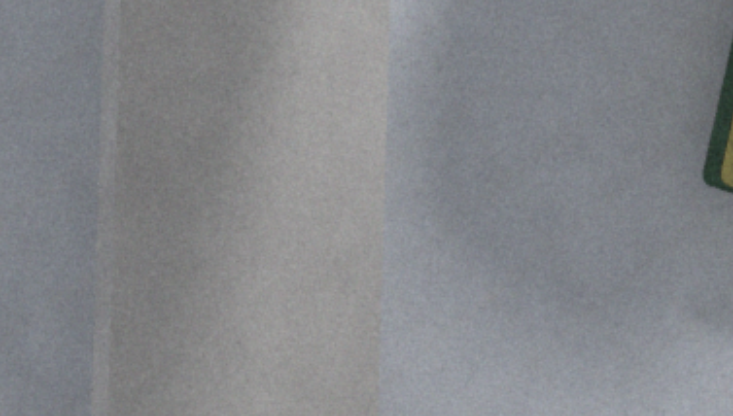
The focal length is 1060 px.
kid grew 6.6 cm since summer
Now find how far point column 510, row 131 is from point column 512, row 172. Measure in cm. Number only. 0.9
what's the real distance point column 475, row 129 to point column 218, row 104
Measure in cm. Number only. 7.1
